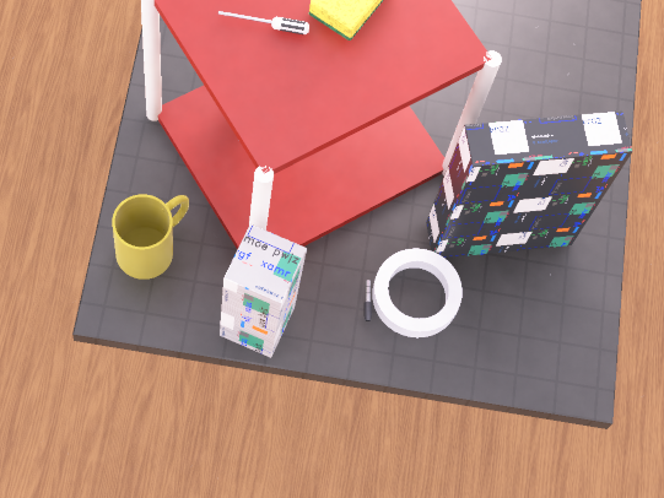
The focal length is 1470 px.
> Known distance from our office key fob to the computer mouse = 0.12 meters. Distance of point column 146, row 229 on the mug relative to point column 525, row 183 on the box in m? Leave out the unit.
0.48
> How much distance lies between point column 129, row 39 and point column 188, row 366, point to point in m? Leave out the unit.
0.69
